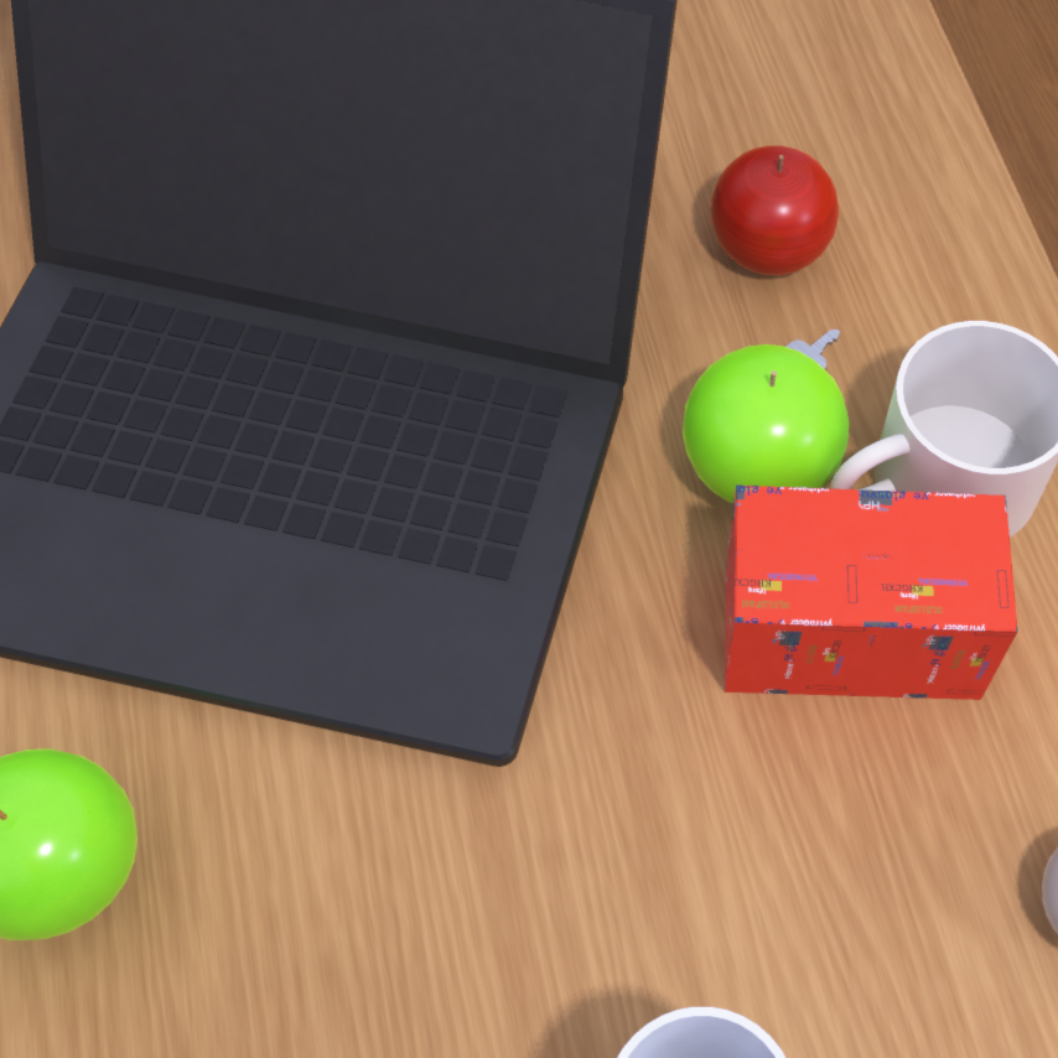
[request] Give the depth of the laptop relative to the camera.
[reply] approximately 30.3in
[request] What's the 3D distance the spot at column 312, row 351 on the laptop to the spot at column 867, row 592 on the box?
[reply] approximately 12.7in
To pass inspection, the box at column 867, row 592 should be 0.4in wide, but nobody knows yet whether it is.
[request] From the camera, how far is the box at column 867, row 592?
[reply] approximately 25.6in
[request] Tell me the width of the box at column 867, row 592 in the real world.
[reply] approximately 4.9in
